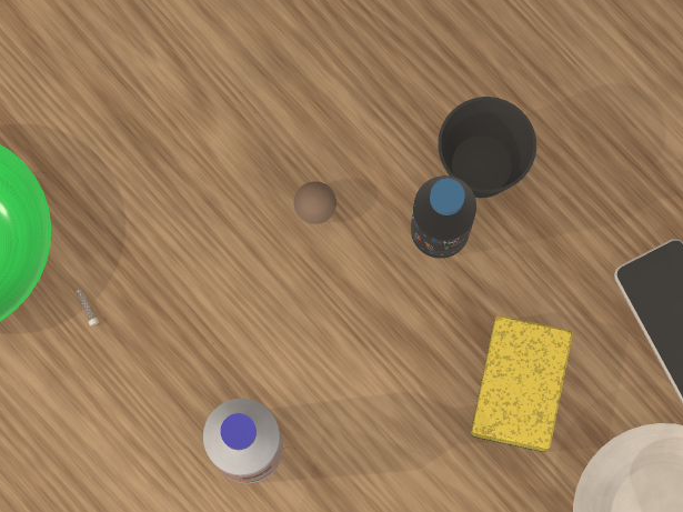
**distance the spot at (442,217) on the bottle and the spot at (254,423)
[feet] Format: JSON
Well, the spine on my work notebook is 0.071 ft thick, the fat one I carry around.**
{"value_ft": 0.8}

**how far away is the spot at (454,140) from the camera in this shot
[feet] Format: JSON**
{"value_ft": 6.2}

